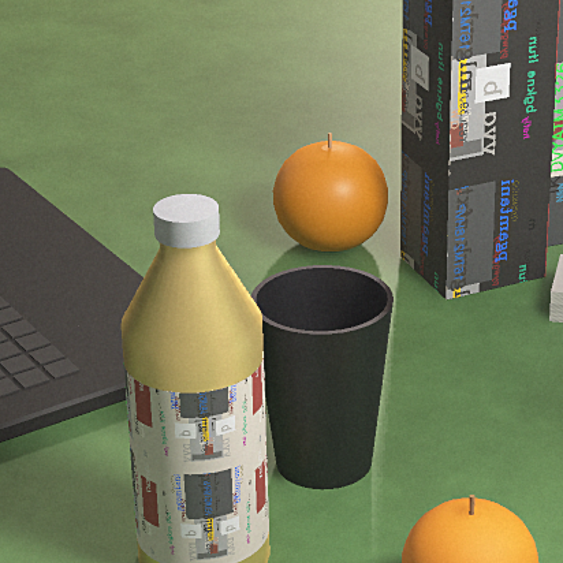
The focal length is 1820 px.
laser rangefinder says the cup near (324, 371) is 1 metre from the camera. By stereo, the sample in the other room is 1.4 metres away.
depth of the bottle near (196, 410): 0.91 metres.
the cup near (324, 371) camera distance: 1 metre.
